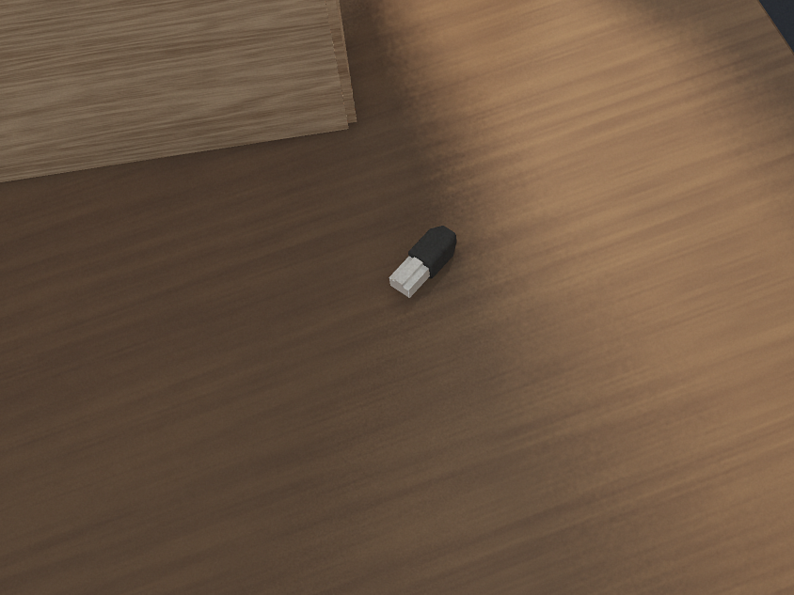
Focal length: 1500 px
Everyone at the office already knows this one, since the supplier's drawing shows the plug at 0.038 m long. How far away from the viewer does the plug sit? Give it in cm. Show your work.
True span ≈ 3.8 cm (given)
Opposite edges: (397, 290), (451, 231)
Apparent span = √((451 - 397)² + (290 - 231)²) = 80 px
Depth = focal length · true span / apparent span = 1500 · 3.8 / 80 = 71.2 cm
